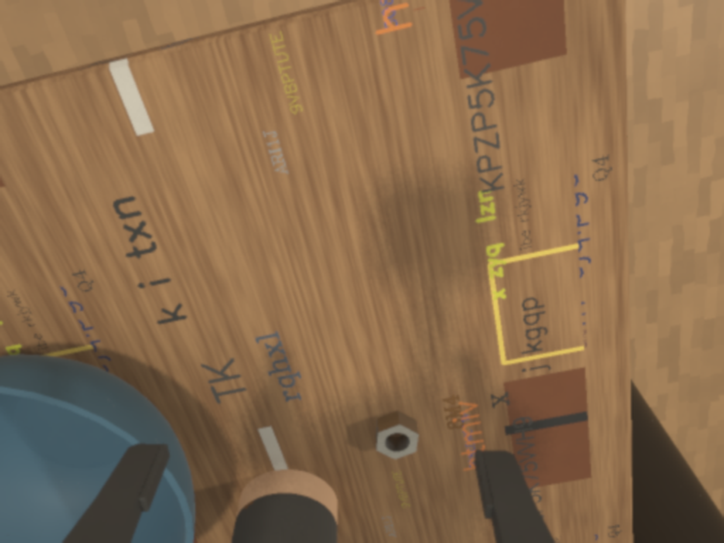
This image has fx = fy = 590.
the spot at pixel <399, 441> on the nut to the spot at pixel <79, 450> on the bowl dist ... 15.7 centimetres.
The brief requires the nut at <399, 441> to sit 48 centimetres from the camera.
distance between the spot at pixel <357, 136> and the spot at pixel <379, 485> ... 18.6 centimetres.
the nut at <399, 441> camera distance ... 29.1 centimetres.
